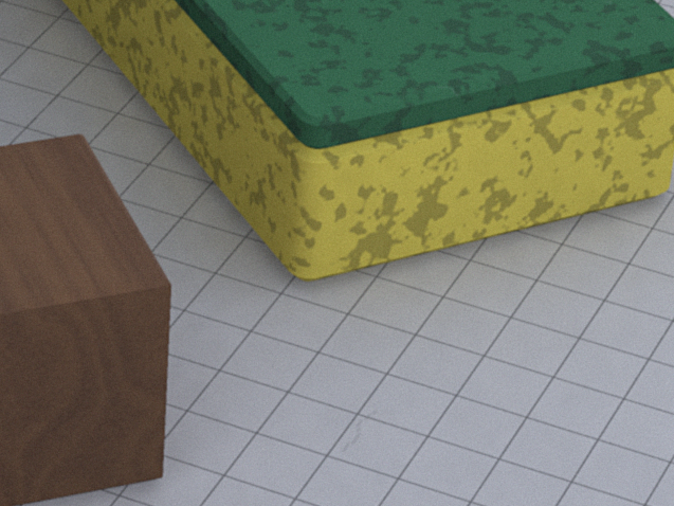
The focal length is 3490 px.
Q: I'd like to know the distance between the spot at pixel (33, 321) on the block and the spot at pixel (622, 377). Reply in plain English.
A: Around 10.5 centimeters, point to point.
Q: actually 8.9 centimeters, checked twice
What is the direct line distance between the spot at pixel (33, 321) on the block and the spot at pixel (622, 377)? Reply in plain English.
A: The stated value is 8.9 centimeters.
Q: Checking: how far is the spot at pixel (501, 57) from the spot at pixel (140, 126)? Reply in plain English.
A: Straight line: 6 centimeters.
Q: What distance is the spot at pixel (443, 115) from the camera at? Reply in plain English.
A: It's 47.4 centimeters away.
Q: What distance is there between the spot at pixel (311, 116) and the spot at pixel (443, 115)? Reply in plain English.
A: It comes to 2 centimeters.
